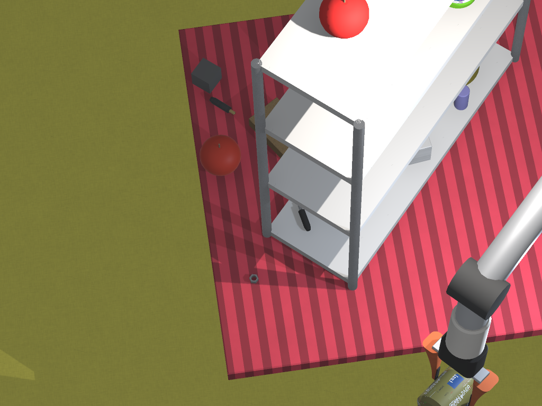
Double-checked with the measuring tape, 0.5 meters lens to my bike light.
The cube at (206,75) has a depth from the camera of 3.26 meters.
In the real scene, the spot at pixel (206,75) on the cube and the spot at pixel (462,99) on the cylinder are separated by 0.43 meters, point to point.
